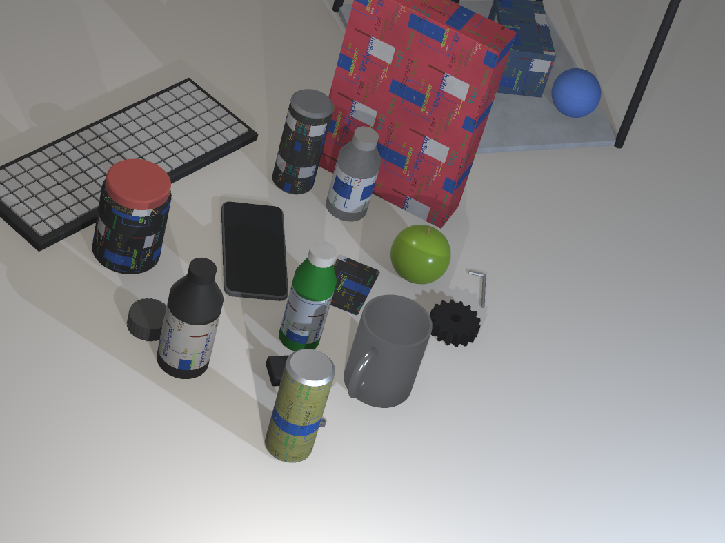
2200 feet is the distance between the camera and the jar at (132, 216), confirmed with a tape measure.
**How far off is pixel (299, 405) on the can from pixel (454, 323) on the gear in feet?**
Approx. 1 foot.

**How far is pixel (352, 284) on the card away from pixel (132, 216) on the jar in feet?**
Approx. 1 foot.

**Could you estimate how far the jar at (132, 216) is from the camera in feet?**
It looks closer to 7.4 feet, so I'd double-check that 2200 feet.

